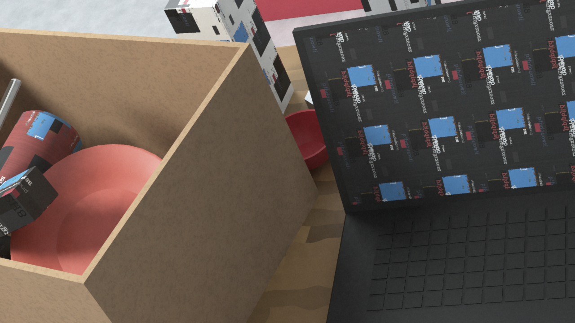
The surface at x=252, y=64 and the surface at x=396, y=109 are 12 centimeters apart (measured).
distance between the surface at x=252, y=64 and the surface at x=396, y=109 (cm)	12
